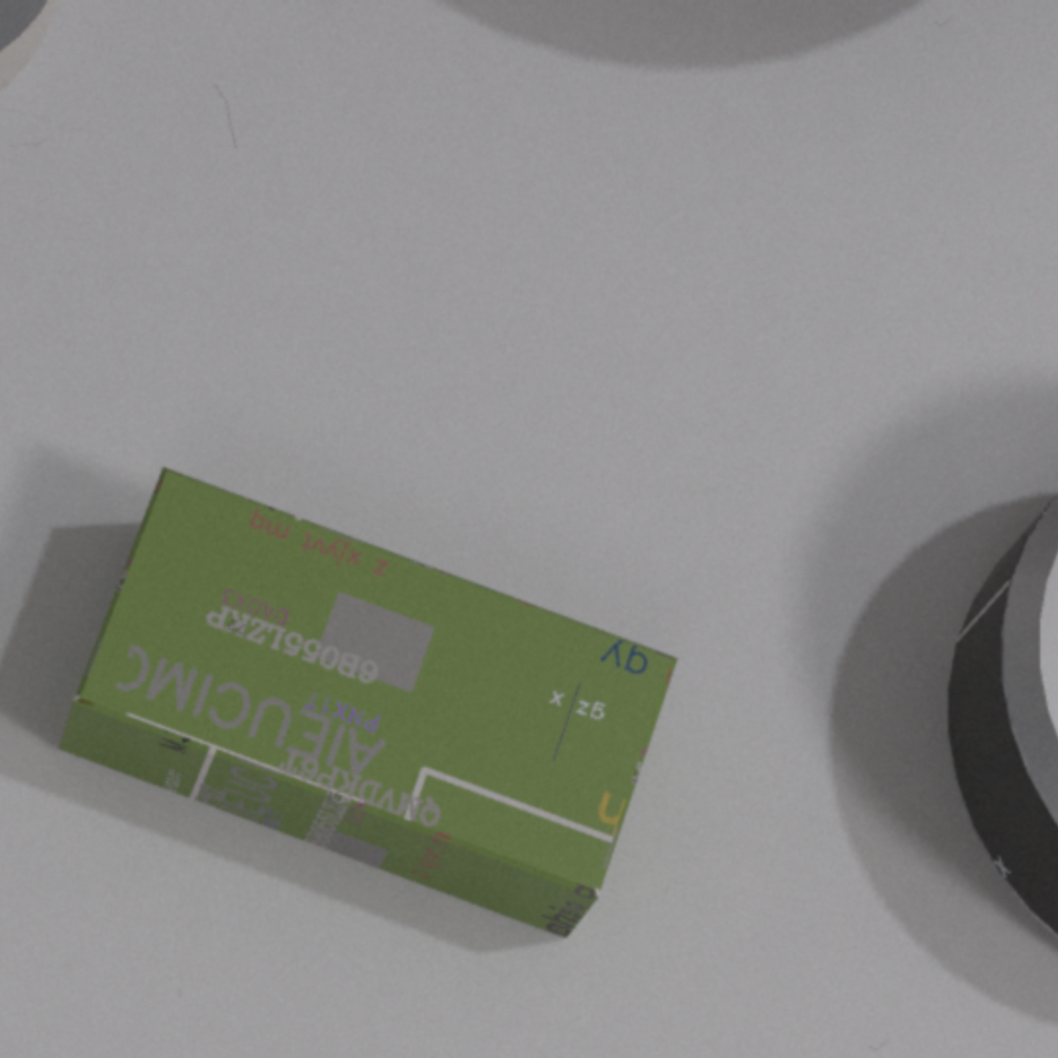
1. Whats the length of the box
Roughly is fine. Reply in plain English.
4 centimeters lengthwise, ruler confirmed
4 centimeters.
